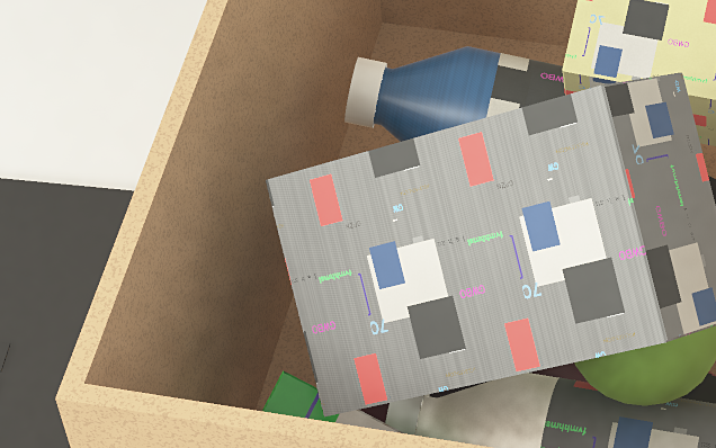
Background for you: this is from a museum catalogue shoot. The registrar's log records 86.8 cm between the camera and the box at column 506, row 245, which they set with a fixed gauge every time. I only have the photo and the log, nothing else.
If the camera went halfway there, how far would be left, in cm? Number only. 43.4
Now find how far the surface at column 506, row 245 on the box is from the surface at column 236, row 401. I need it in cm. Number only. 20.1
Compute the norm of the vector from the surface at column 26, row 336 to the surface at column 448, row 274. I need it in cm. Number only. 26.3
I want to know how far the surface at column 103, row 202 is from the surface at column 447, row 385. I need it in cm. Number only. 28.2
